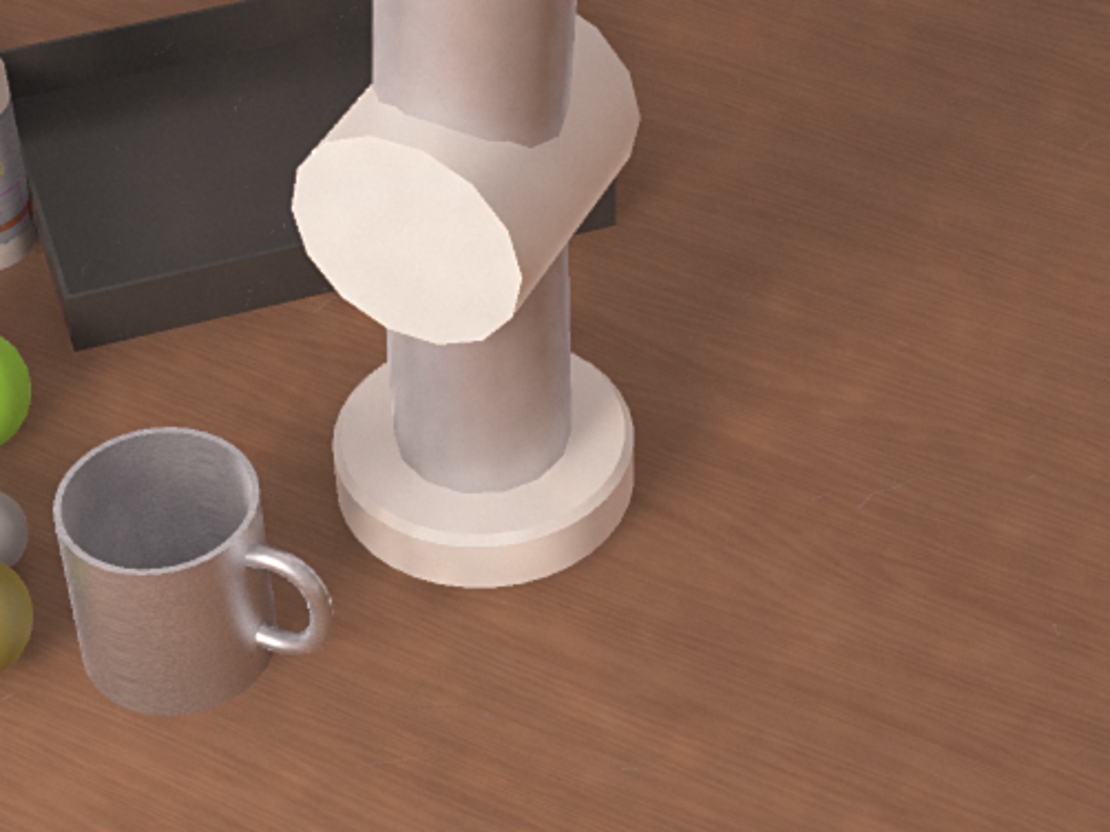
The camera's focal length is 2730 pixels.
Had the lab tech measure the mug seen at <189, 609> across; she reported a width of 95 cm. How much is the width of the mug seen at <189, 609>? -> It looks closer to 95 mm, so I'd double-check that 95 cm.
